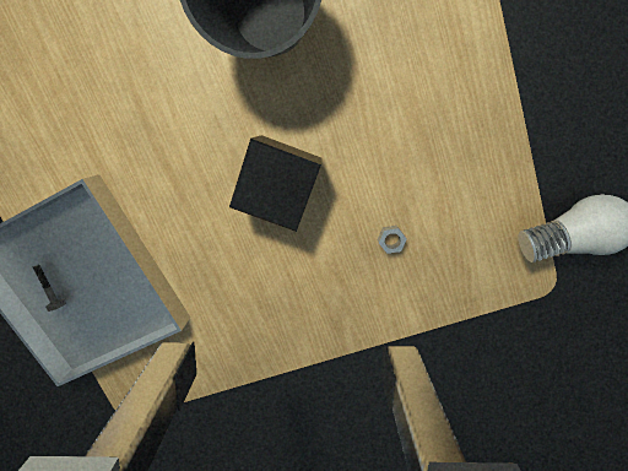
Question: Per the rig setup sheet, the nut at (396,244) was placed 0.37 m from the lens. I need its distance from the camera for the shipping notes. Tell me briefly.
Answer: Measured from the camera, the nut at (396,244) is 0.37 m away.

